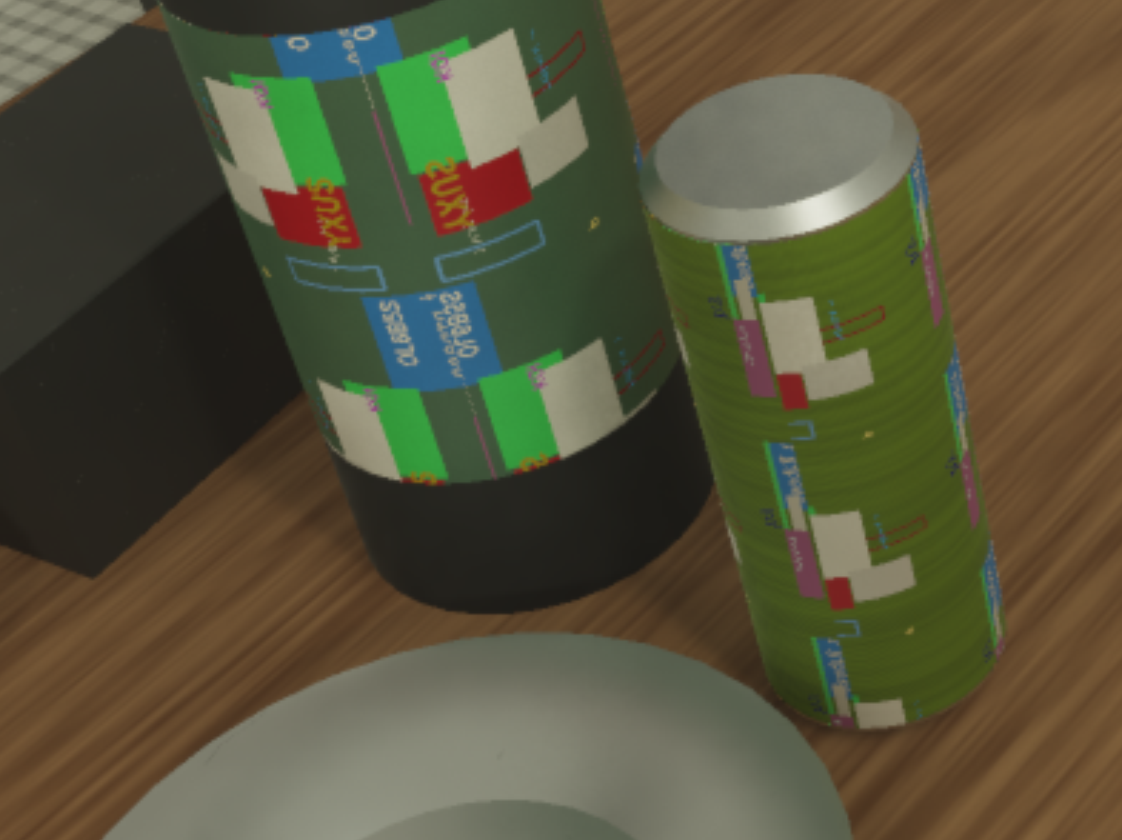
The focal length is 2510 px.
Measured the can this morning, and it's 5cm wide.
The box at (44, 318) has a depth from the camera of 58cm.
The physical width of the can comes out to 5cm.
